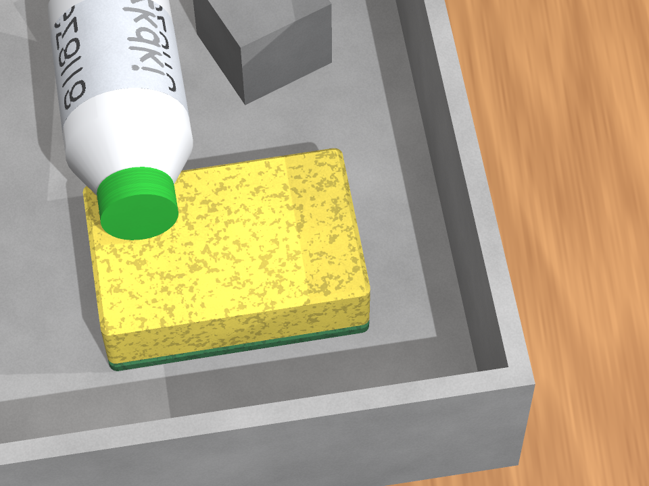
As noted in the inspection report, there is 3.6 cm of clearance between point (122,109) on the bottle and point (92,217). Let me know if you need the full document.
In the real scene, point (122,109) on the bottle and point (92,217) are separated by 3.6 cm, point to point.
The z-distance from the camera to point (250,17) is 58.7 cm.
